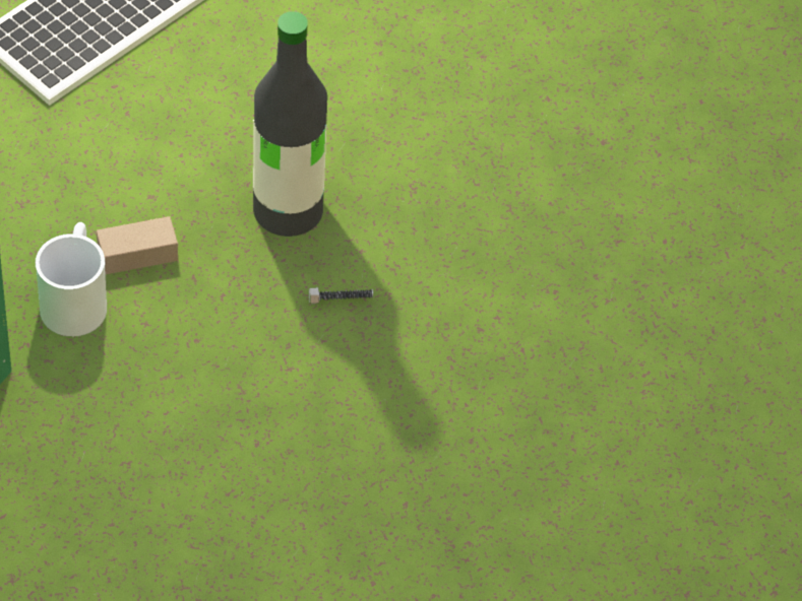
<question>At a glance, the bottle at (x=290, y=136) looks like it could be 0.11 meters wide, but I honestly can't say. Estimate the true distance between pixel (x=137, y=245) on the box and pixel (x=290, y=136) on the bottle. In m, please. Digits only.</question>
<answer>0.21</answer>
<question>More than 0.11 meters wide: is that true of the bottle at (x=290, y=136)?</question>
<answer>no</answer>
